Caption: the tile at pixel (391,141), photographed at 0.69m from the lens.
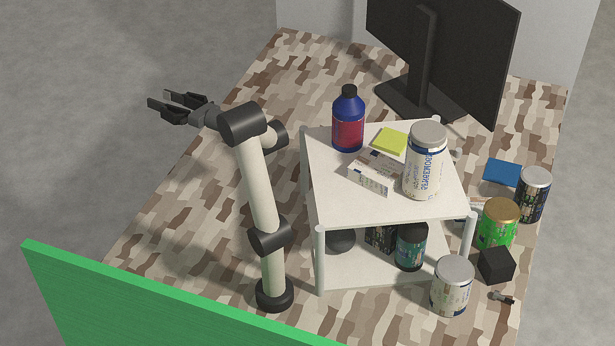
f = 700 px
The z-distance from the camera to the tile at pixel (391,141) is 0.69m.
